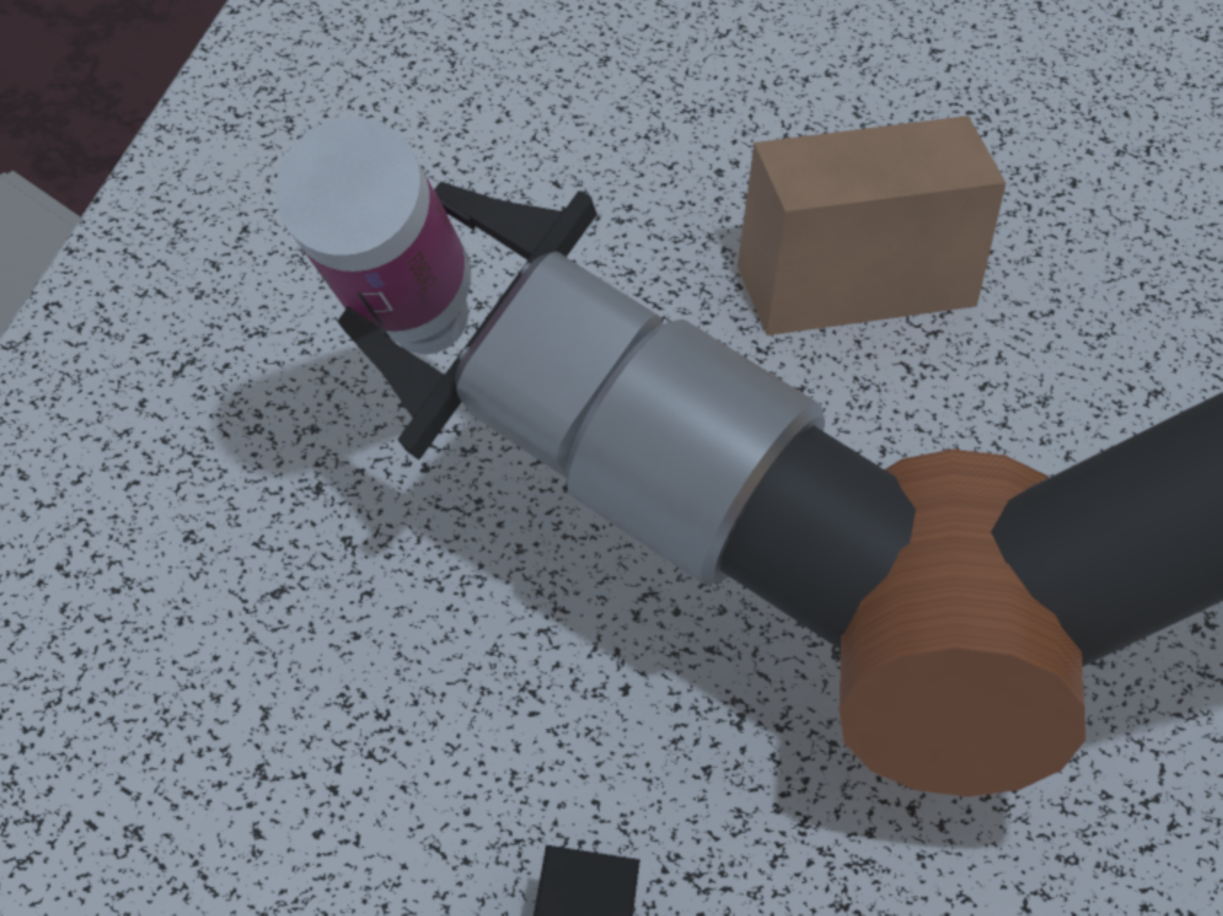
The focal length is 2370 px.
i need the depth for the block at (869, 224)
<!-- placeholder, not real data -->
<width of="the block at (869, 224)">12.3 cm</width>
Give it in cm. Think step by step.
Actual size: about 10.0 cm
Opposite edges: (740, 241), (1000, 207)
Apparent size = sqrt((1000 - 740)^2 + (241 - 207)^2) = 262 px
Distance = focal length * actual size / apparent size = 2370 * 10.0 / 262 = 90.5 cm
